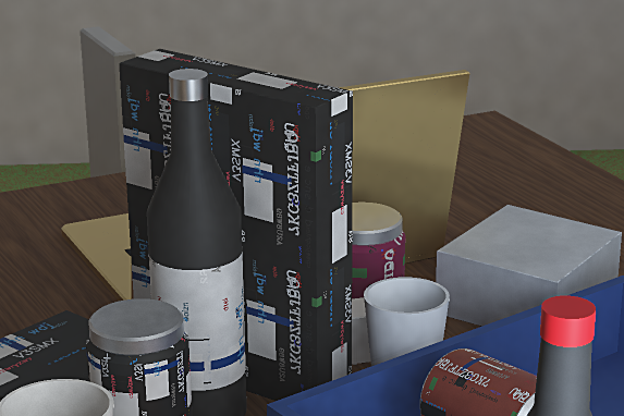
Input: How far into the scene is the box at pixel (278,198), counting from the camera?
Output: around 1.29 meters
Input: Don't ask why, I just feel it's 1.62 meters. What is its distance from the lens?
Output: around 1.29 meters
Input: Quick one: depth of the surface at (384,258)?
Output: around 1.45 meters
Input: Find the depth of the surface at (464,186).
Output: around 1.84 meters
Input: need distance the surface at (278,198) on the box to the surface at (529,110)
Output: around 2.73 meters
